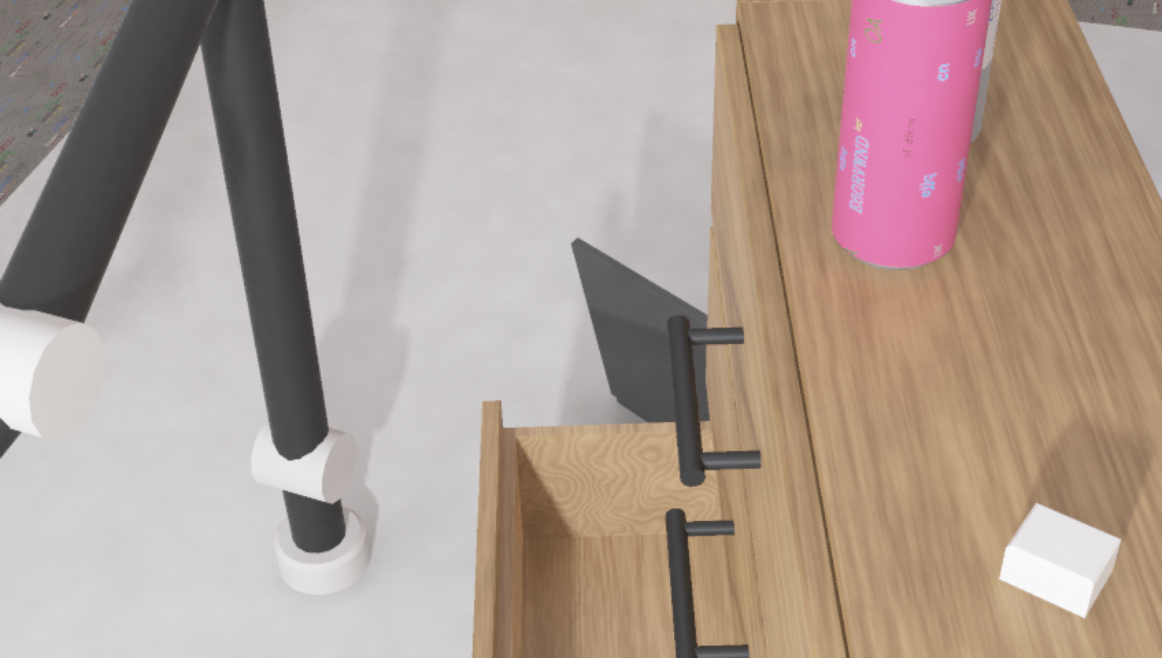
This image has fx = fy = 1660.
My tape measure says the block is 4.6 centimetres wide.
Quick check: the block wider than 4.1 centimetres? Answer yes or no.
yes
